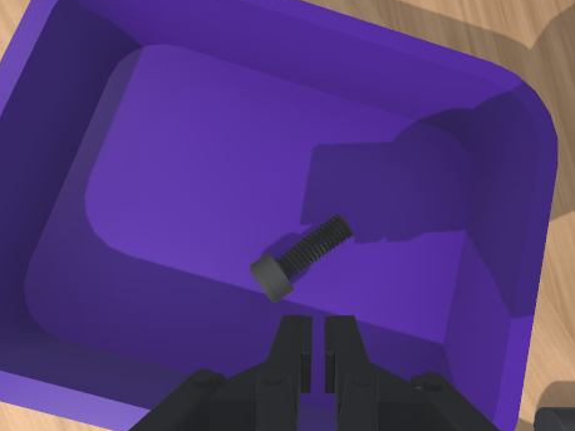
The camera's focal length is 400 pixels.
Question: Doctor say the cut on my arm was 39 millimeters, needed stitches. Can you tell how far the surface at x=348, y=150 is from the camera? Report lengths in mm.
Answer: It's 186 millimeters away.

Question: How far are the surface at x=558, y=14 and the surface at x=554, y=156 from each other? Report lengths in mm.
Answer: Roughly 122 millimeters in a straight line.

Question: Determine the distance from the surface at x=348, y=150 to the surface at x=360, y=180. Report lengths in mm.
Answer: Estimated: 15 millimeters.

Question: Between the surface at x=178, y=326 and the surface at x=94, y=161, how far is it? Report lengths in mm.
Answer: approx 80 millimeters

